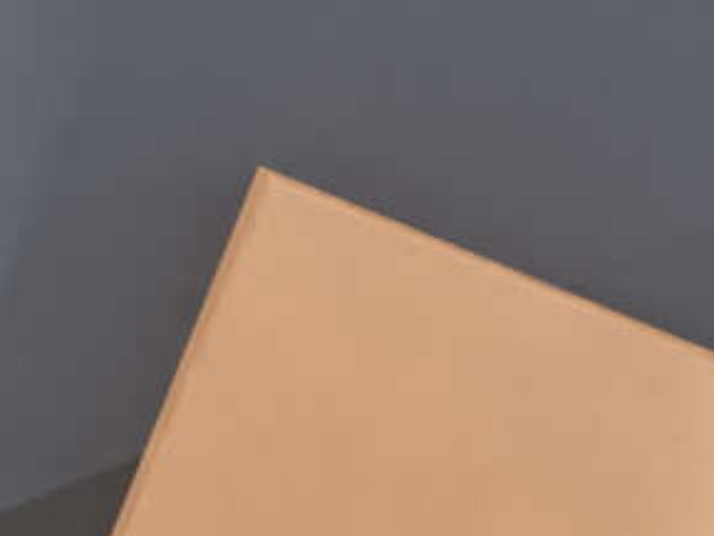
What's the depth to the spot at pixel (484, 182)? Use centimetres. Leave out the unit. 22.4
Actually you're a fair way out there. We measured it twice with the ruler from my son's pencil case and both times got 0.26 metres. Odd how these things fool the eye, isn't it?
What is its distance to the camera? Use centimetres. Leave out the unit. 26
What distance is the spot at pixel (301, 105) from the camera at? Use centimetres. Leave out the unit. 25.5
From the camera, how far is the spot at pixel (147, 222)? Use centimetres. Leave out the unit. 25.5
